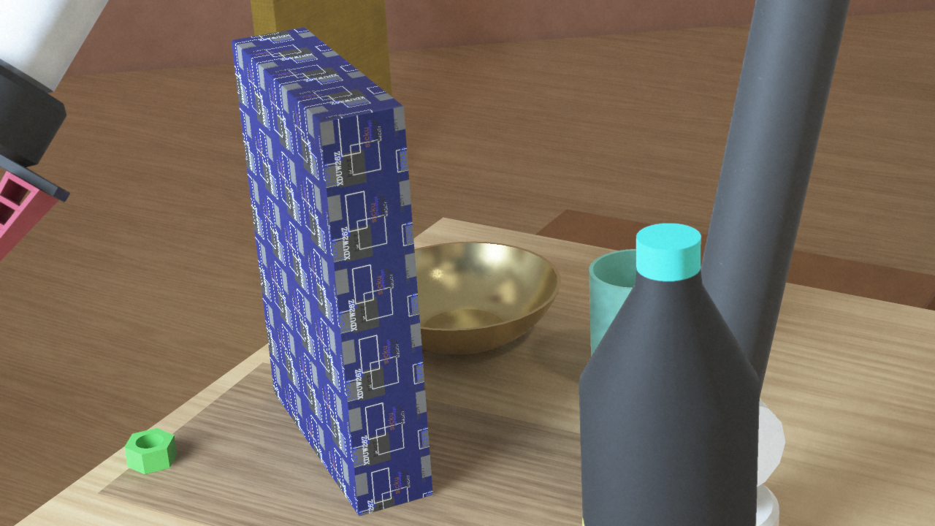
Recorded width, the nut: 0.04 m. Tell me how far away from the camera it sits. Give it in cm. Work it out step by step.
Physical span = 4.0 cm (as stated)
Edge pixels: (125, 455), (175, 447)
Apparent span = √((175 − 125)² + (455 − 447)²) = 51 px
Focal length ≈ 1620 px
Distance from the camera = focal length × physical span / apparent span = 1620 × 4.0 / 51 = 127.1 cm
